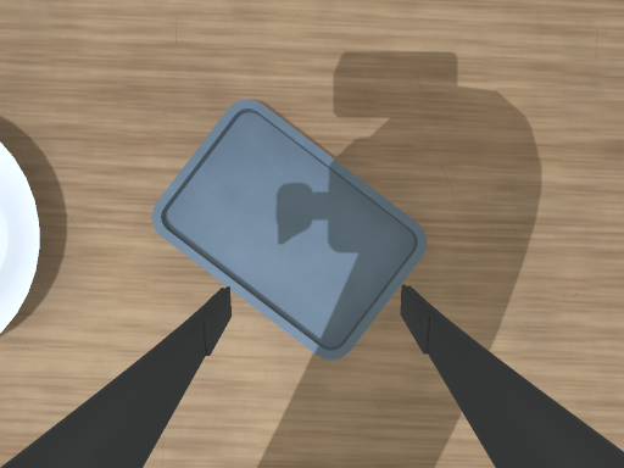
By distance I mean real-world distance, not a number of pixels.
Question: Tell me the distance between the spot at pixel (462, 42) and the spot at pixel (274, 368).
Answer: 26.3 cm

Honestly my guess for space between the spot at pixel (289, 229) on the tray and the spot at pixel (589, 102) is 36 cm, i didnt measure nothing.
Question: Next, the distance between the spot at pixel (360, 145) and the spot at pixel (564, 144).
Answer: 14.4 cm

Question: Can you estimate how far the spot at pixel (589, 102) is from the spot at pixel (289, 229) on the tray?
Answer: 22.8 cm

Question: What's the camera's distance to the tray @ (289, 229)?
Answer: 23.1 cm

